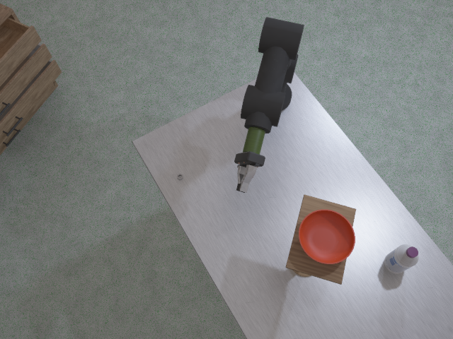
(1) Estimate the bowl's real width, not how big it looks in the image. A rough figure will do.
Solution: 14 centimeters
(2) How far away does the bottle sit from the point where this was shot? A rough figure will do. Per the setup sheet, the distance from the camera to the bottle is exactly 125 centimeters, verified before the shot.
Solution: 125 centimeters
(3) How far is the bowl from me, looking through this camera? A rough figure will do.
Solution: 111 centimeters
